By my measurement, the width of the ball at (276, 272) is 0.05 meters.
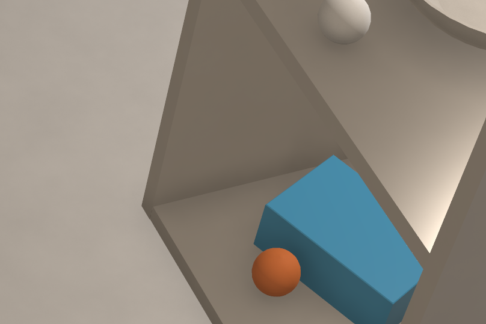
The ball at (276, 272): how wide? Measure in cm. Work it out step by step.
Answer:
Actual span = 5.0 cm (given)
No estimate is needed, so the answer is 5.0 cm.
